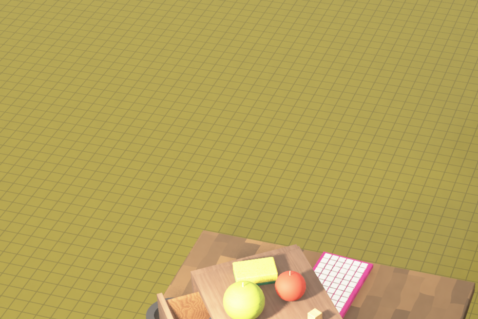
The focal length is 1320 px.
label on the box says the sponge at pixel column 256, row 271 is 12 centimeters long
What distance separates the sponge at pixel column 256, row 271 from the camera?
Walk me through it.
True size = 12.0 cm (from the question)
Opposite edges: (234, 275), (276, 269)
Size in the image = sqrt((276 - 234)**2 + (275 - 269)**2) = 42 px
Distance from the camera = focal length * true size / size in the image = 1320 * 12.0 / 42 = 377.1 cm
